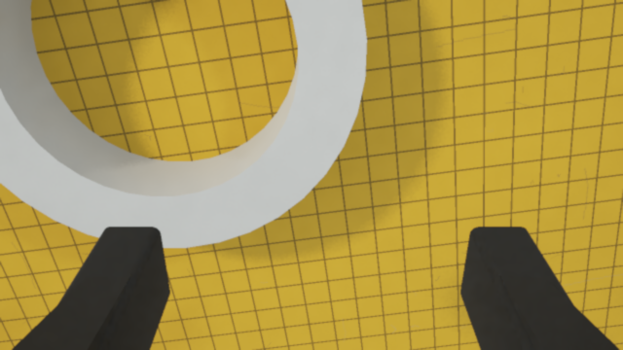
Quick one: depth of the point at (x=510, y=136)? about 0.169 metres
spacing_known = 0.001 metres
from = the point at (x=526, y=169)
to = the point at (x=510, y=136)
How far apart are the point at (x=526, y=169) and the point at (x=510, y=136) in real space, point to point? It looks closer to 0.014 metres, so I'd double-check that 0.001 metres.
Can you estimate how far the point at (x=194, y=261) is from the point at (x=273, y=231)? about 0.03 metres
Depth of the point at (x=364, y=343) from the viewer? about 0.205 metres
